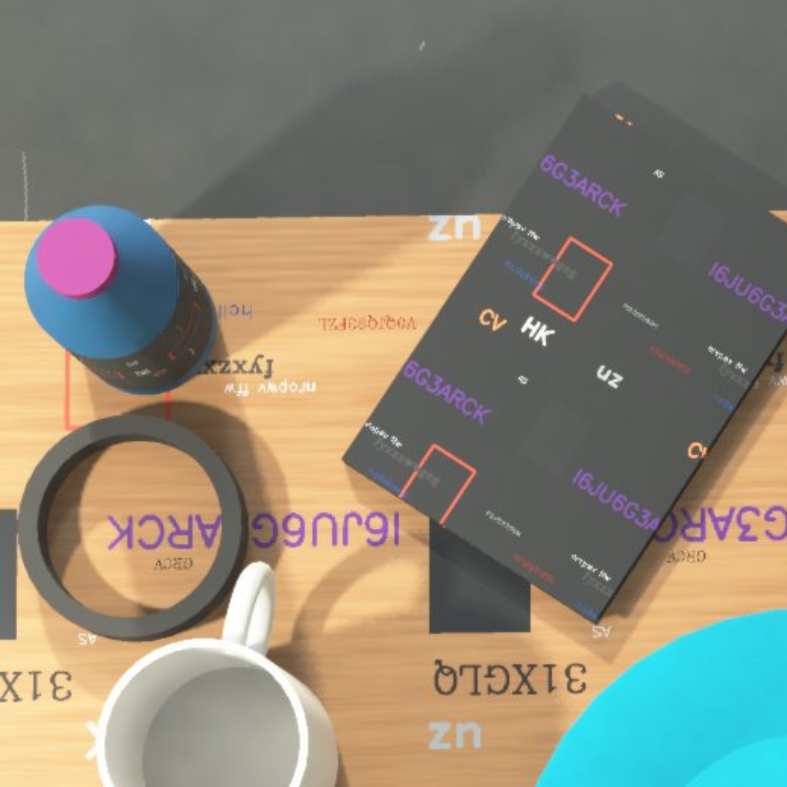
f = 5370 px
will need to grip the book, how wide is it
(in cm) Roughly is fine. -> 13 centimetres.
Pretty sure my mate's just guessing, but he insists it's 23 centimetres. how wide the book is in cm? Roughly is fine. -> 13 centimetres.
